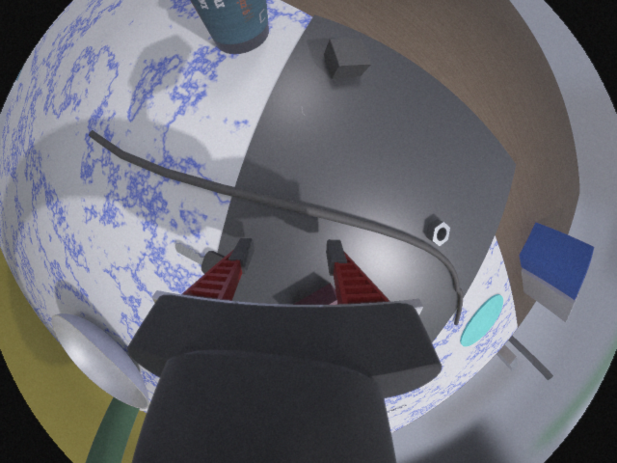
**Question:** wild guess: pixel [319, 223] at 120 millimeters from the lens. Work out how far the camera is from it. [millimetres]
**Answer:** 148 millimeters

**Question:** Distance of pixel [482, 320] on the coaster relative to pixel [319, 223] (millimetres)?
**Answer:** 315 millimeters

